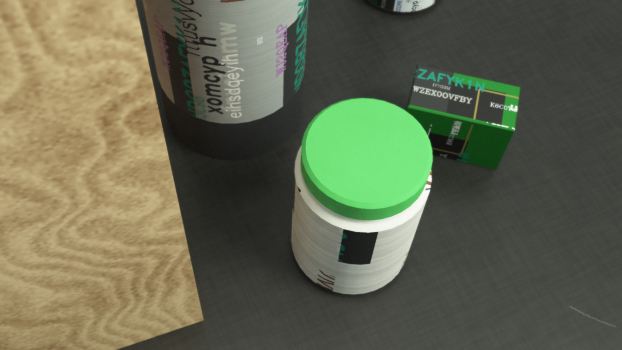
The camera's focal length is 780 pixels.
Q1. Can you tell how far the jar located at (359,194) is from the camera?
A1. The jar located at (359,194) is at a depth of 0.351 m.

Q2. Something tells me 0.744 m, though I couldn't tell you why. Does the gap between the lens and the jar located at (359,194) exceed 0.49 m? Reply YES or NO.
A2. NO

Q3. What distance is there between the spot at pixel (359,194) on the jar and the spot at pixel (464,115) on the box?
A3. Measured in 3D, the distance from the spot at pixel (359,194) on the jar to the spot at pixel (464,115) on the box is 0.126 m.

